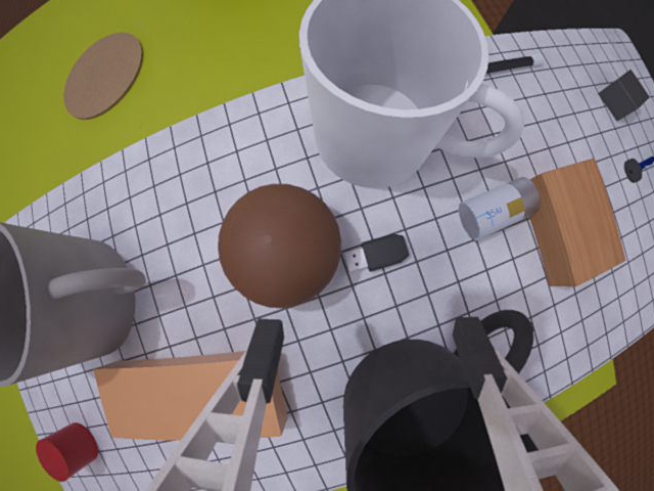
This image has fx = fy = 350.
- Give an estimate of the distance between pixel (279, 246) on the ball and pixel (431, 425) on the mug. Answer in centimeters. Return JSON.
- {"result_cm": 15.6}
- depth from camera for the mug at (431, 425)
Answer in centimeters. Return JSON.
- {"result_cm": 20.5}
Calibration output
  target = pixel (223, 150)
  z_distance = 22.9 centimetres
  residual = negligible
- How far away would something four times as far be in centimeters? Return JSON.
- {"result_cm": 91.6}
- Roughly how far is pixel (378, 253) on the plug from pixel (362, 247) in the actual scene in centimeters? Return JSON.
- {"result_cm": 1.1}
